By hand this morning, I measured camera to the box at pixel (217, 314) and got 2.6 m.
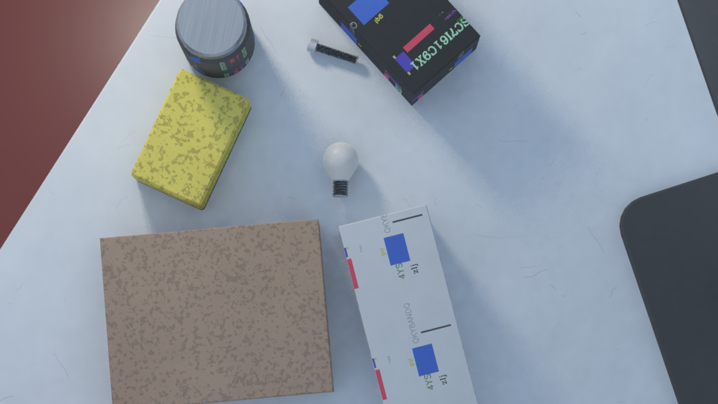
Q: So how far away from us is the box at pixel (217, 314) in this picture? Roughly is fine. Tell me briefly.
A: Depth: 2.6 m.
